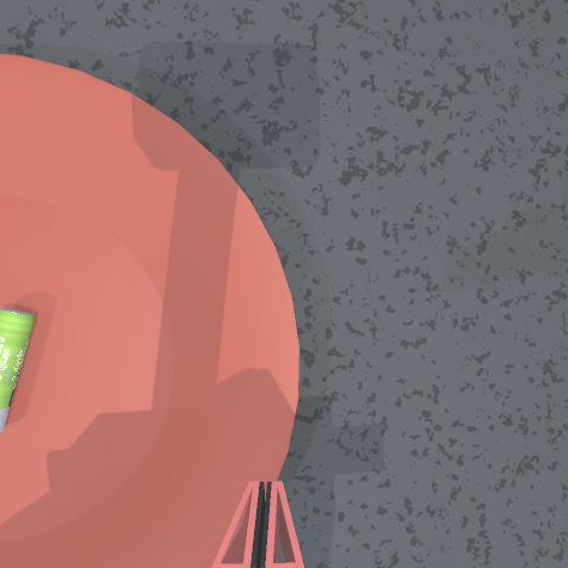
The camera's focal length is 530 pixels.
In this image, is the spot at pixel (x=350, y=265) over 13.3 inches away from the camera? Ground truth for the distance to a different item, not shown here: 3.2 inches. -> no
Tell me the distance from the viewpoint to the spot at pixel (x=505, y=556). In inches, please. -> 10.2
